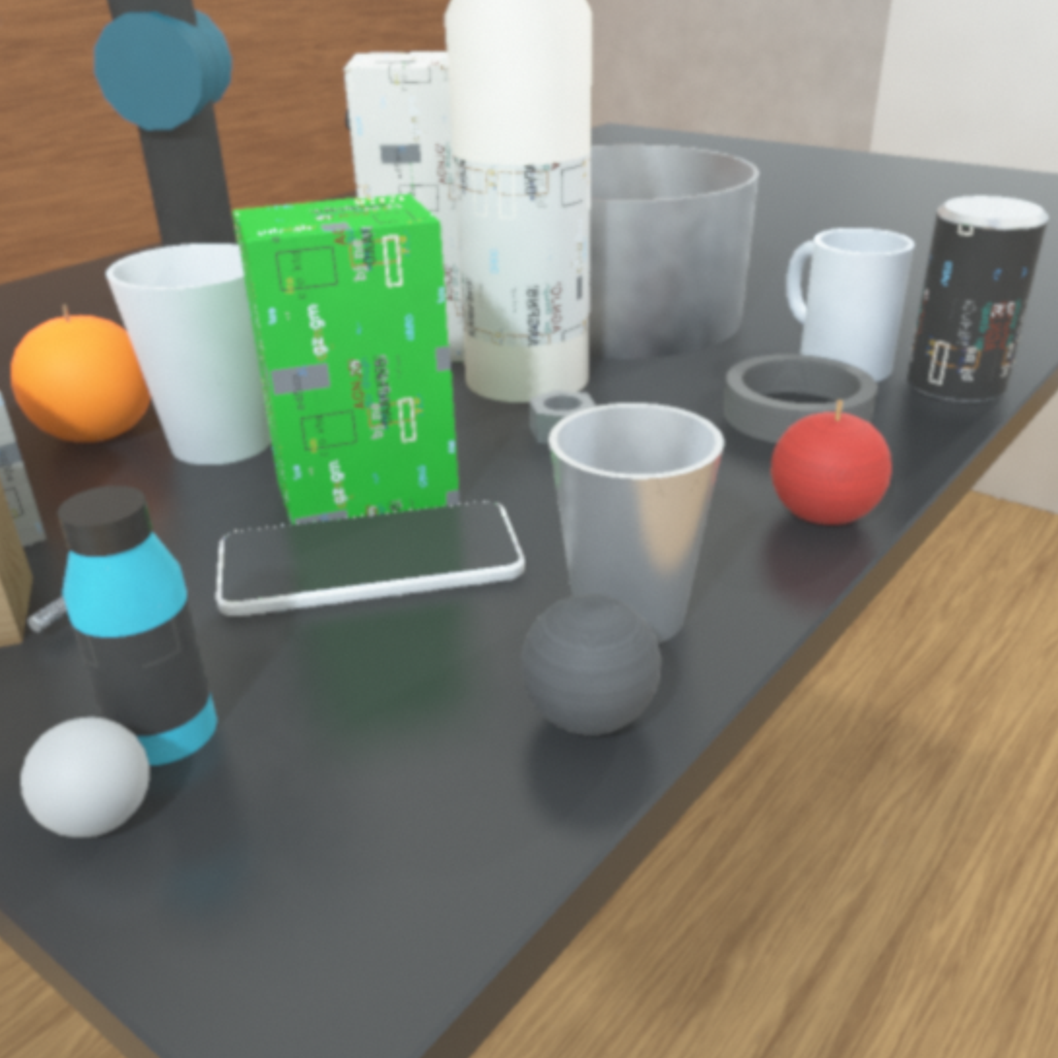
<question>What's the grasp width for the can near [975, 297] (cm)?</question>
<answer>6.4</answer>
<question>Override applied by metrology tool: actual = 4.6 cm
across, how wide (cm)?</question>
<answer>4.6</answer>
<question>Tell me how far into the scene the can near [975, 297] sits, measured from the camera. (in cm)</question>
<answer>47.3</answer>
